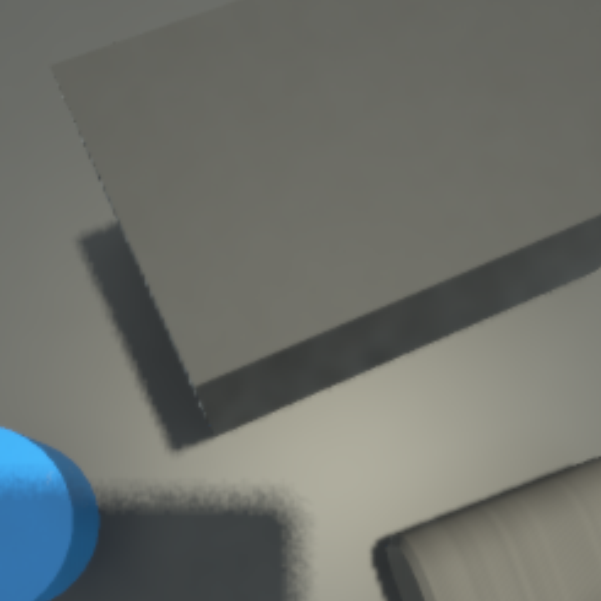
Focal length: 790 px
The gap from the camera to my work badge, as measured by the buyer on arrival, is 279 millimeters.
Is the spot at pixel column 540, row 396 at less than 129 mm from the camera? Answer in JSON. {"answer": false}
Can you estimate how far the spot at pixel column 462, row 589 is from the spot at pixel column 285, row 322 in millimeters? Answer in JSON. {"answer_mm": 56}
